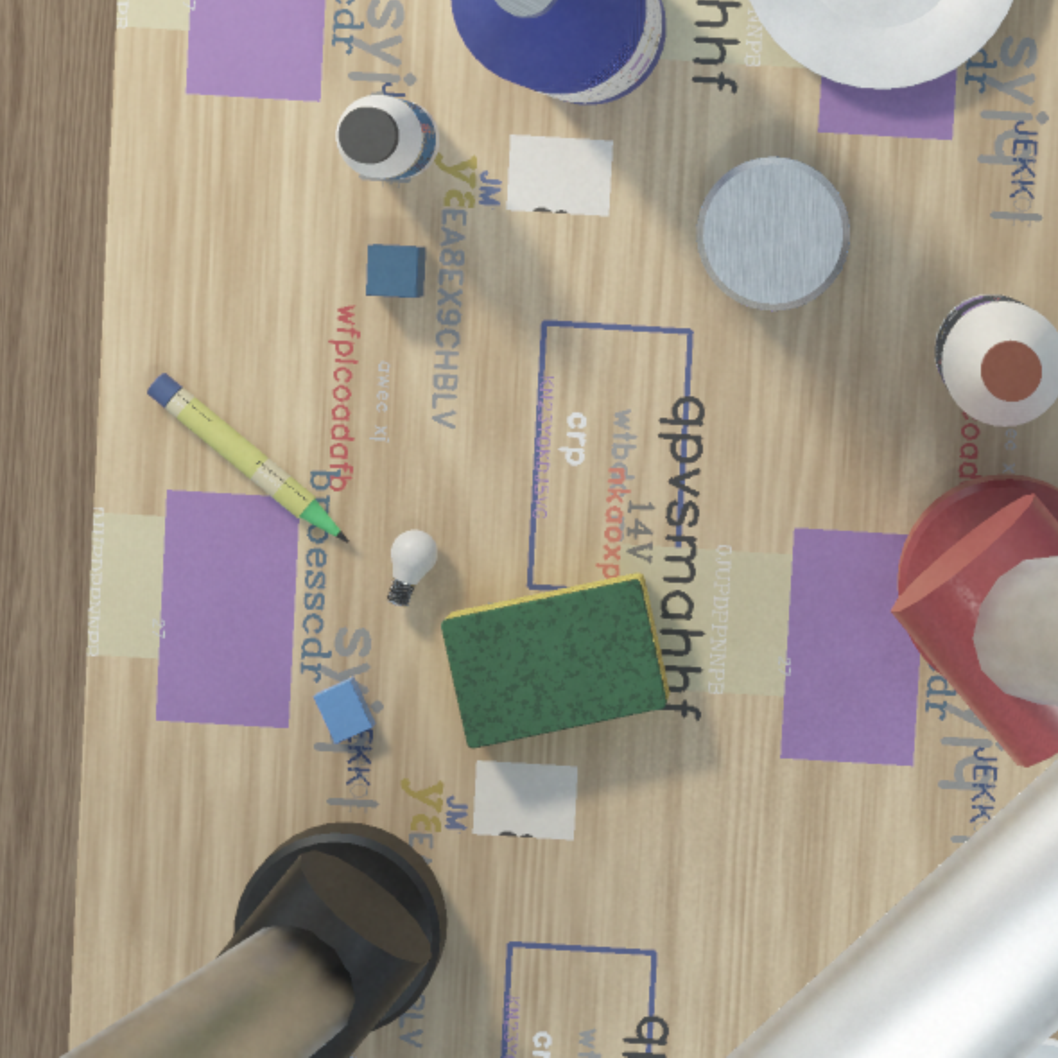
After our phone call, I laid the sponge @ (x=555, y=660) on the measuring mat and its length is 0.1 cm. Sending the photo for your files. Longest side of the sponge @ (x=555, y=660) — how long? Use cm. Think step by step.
0.1 cm can't be right, so I'll go by the picture.
Distance from the camera ≈ 150.8 cm
Edges: (454, 682), (657, 639)
Apparent span = √((657 − 454)² + (682 − 639)²) = 208 px
Focal length ≈ 2710 px
Actual span = distance from the camera × apparent span / focal length = 150.8 × 208 / 2710 = 11.6 cm
